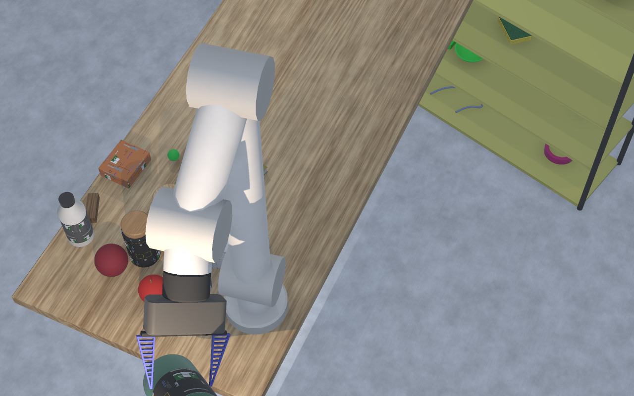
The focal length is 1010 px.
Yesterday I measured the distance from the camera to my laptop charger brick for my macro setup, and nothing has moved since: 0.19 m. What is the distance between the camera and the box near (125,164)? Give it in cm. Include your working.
Actual size ≈ 8.1 cm
Edge pixels: (110, 152), (139, 174)
Apparent size = √((139 - 110)² + (174 - 152)²) = 36 px
Depth = focal length · actual size / apparent size = 1010 · 8.1 / 36 = 227.2 cm
